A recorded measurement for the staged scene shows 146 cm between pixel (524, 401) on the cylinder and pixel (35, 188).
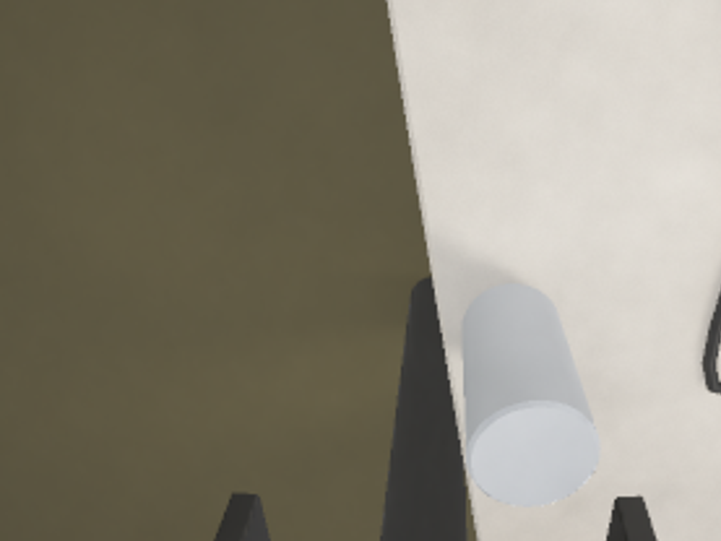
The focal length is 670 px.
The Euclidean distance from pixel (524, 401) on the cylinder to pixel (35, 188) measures 146 cm.
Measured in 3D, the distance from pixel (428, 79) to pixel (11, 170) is 142 cm.
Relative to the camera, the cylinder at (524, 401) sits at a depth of 20 cm.
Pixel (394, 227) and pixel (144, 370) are 71 cm apart.
